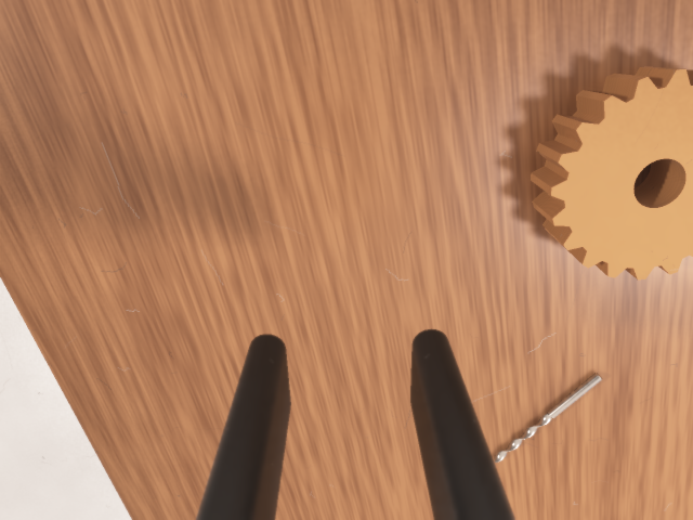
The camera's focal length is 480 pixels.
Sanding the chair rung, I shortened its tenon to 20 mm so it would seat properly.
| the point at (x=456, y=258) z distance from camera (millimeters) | 166 |
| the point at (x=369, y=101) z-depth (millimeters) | 145 |
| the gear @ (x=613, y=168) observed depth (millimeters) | 135 |
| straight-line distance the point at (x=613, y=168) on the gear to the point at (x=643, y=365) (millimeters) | 90 |
